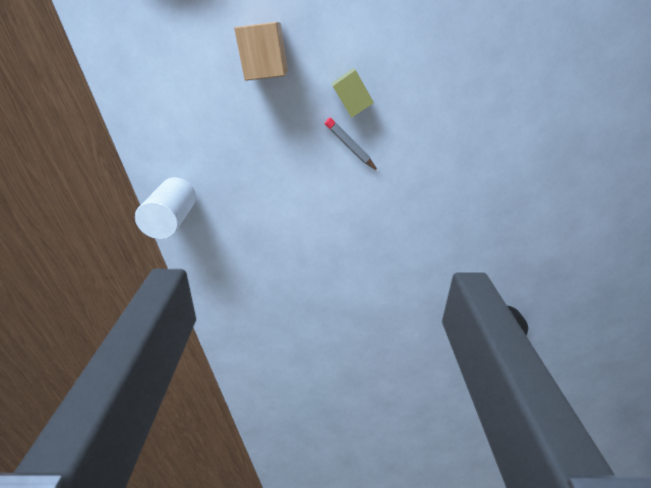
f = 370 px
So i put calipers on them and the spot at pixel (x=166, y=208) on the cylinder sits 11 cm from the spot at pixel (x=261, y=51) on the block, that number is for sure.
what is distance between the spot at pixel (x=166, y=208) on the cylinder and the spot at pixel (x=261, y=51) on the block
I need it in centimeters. 11 centimetres
